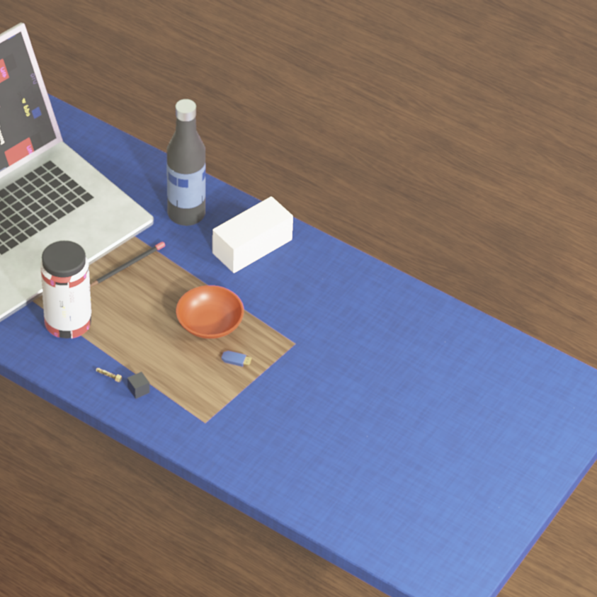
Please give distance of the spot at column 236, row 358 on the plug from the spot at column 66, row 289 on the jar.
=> Approx. 0.28 m
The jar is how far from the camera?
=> Approx. 3.24 m
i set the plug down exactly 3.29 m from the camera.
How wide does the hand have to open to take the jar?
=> Approx. 0.07 m
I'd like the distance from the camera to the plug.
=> 3.29 m
